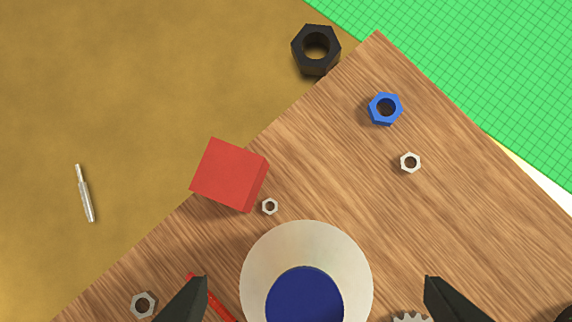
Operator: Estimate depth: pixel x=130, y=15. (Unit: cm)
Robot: about 40.3cm
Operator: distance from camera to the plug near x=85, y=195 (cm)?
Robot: about 37.2cm
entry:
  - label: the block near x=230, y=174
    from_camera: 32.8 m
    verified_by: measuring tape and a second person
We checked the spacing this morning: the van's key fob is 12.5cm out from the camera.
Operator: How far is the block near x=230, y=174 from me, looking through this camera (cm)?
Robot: It looks closer to 32.8cm, so I'd double-check that 32.8 m.
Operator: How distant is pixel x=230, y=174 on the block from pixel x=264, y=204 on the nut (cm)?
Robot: about 4.9cm
